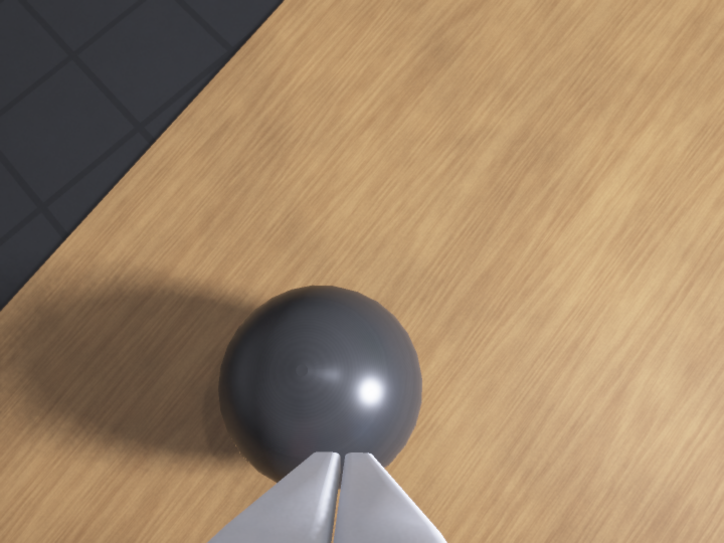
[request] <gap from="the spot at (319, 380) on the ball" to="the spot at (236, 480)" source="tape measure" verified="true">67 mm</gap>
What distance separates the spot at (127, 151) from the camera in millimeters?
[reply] Around 237 mm
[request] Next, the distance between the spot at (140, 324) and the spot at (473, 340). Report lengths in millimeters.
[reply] Around 108 mm
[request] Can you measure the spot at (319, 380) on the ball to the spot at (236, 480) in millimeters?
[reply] 67 mm
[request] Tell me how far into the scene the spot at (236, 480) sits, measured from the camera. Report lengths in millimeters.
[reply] Around 197 mm
